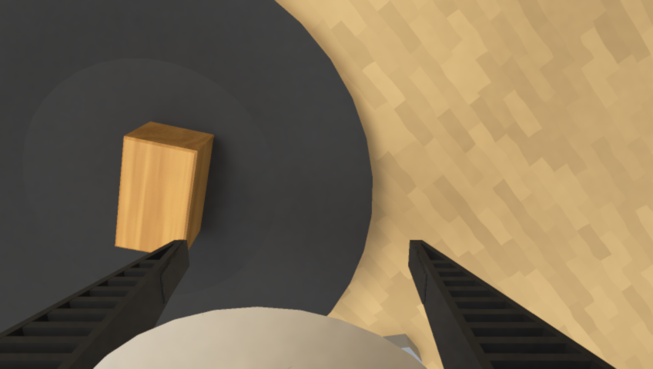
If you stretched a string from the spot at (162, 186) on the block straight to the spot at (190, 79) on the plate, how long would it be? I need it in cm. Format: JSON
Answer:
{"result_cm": 6}
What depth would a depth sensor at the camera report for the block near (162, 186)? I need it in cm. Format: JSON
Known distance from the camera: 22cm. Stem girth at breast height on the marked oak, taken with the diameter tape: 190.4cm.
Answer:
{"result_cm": 22}
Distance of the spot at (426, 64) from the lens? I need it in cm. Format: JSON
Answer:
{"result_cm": 24.5}
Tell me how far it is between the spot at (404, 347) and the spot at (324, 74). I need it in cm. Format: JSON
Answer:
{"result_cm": 17.9}
